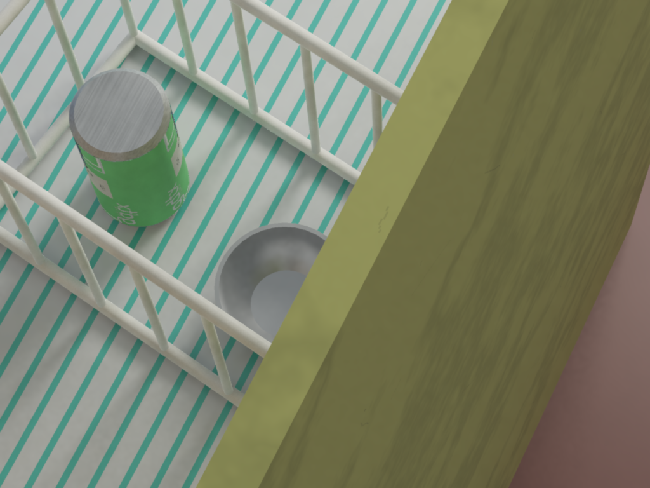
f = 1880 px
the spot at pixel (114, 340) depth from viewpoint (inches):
50.4
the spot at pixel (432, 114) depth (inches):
28.1
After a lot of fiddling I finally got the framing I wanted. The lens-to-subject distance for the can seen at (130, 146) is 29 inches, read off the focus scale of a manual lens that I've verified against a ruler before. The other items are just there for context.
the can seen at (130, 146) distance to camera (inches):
29
